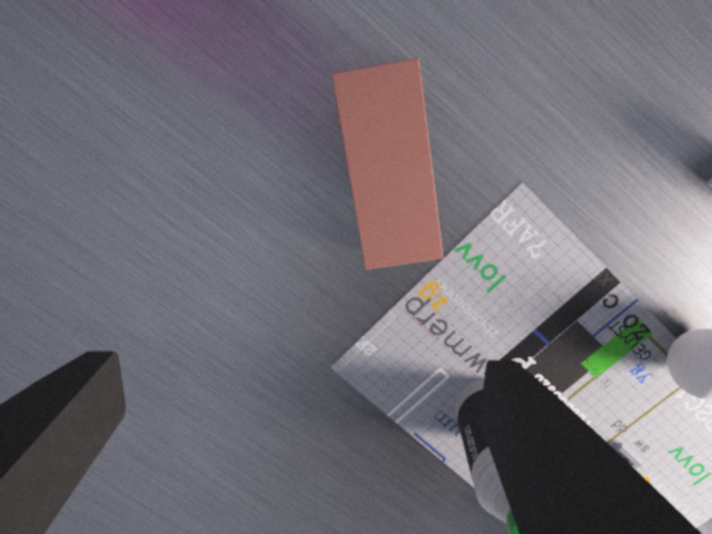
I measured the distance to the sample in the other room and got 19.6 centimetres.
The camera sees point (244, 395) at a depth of 47.5 centimetres.
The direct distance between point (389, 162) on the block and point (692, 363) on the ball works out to 28 centimetres.
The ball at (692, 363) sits 40.2 centimetres from the camera.
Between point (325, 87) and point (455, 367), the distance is 25.7 centimetres.
